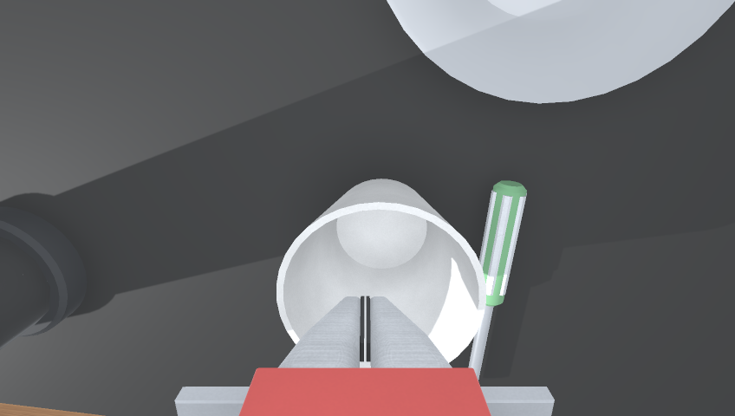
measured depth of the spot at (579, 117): 21.1 centimetres
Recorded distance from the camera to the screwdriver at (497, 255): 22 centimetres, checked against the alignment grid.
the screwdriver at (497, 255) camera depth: 22 centimetres
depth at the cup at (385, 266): 24.3 centimetres
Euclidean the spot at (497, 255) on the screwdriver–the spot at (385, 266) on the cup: 7 centimetres
